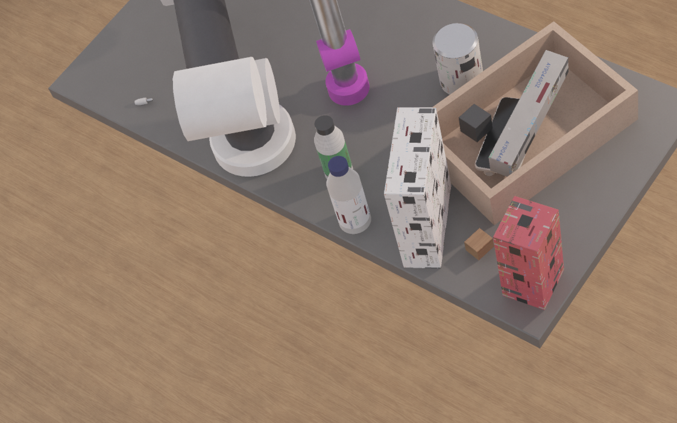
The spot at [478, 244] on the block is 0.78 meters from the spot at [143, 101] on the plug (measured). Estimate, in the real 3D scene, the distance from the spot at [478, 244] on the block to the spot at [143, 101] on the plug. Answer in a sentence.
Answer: Going straight from the spot at [478, 244] on the block to the spot at [143, 101] on the plug covers 0.78 meters.
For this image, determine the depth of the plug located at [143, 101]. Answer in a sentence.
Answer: The camera sees the plug located at [143, 101] at a depth of 2.87 meters.
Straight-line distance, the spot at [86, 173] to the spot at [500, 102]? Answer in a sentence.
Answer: In the real scene, the spot at [86, 173] and the spot at [500, 102] are separated by 1.82 meters, point to point.
